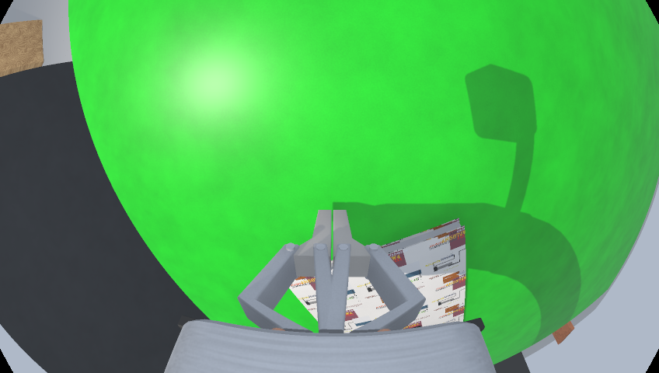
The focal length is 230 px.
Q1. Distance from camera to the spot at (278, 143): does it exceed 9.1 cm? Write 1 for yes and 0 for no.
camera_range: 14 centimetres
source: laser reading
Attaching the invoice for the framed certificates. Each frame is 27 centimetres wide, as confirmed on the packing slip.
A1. 1

